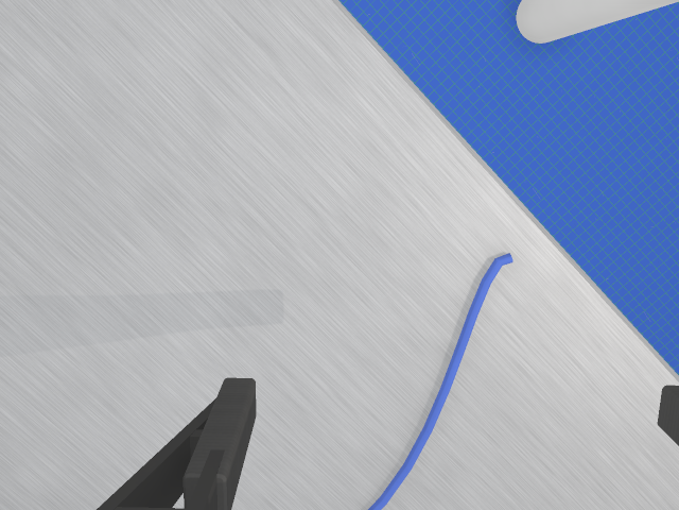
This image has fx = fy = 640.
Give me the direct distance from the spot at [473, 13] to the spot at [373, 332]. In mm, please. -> 991 millimeters.
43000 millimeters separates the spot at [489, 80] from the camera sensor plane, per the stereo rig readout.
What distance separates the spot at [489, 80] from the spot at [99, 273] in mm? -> 1008 millimeters.
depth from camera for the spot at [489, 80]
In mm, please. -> Roughly 1133 millimeters. The 43000 millimeters figure must have the wrong number or unit.
